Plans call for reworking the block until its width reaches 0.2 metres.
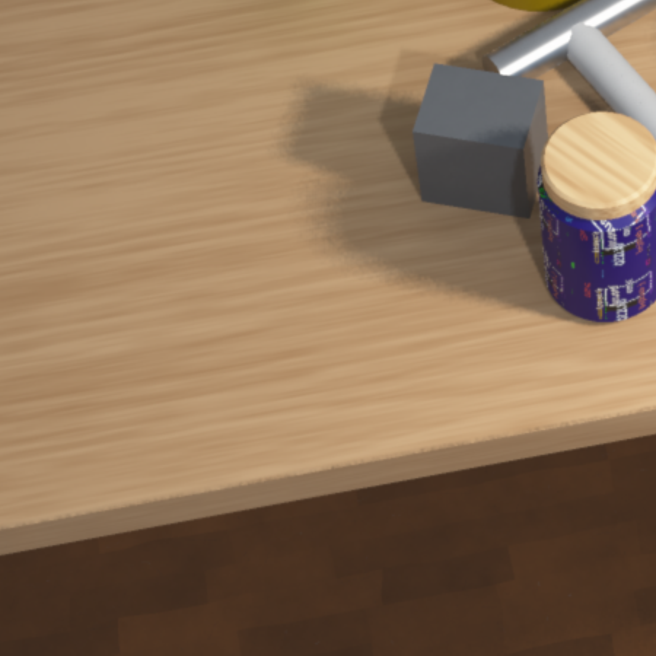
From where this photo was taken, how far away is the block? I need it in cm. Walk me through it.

Actual size ≈ 7.3 cm
Edge pixels: (413, 129), (541, 150)
Size in the image = √((541 - 413)² + (150 - 129)²) = 130 px
Focal length ≈ 3400 px
Distance from the camera = focal length × actual size / size in the image = 3400 × 7.3 / 130 = 190.9 cm
